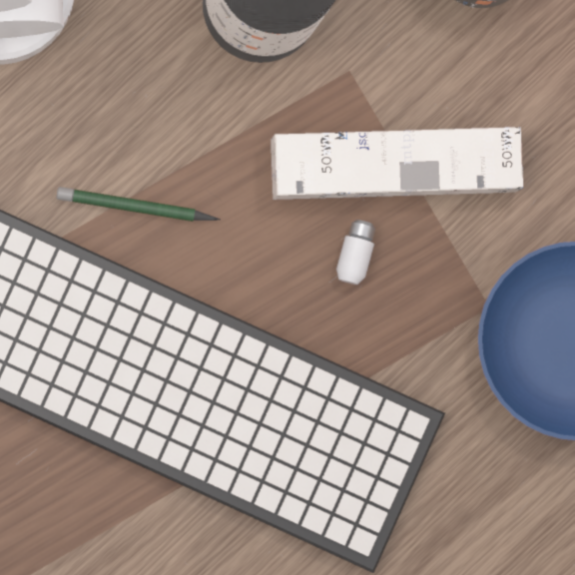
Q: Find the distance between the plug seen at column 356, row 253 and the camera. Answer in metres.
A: The depth is 2.4 m.
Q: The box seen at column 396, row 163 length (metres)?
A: I'd say 0.2 m.
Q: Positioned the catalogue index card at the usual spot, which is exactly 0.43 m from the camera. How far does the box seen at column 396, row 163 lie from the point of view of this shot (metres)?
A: Roughly 2.4 m.
